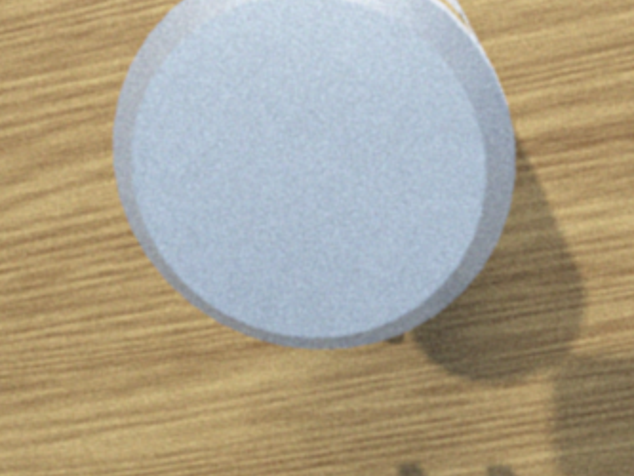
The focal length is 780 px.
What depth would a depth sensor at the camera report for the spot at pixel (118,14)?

0.229m

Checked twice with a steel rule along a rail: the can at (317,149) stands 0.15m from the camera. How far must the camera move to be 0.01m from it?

0.14m

